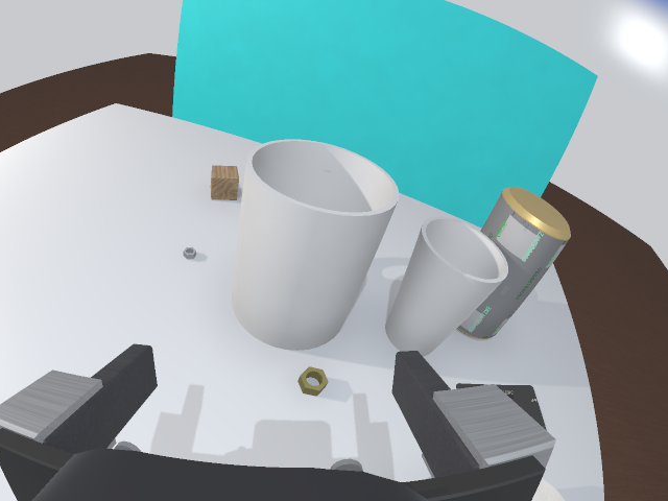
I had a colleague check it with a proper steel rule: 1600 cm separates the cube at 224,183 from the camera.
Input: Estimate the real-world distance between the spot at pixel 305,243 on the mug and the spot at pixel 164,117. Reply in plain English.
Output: That's roughly 46 cm.
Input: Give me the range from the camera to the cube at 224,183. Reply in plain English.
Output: About 33 cm, going by the photo. Is 1600 cm a typo?
